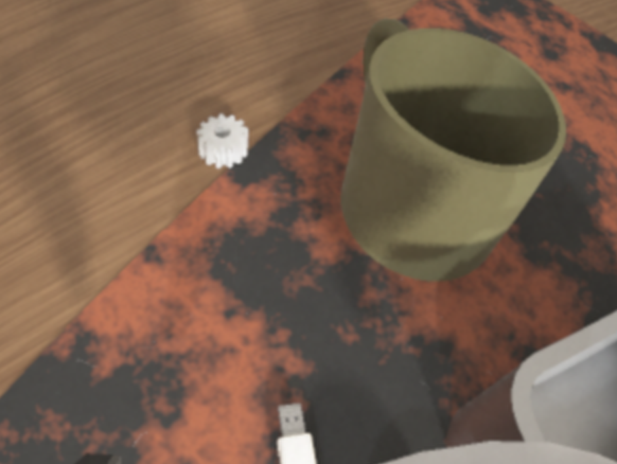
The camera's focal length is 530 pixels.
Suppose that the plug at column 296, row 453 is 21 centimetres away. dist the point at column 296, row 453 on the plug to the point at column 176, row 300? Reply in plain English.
The vector from the point at column 296, row 453 on the plug to the point at column 176, row 300 has a length of 9.8 centimetres.
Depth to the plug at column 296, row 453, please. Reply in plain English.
Measured from the camera, the plug at column 296, row 453 is 21 centimetres away.
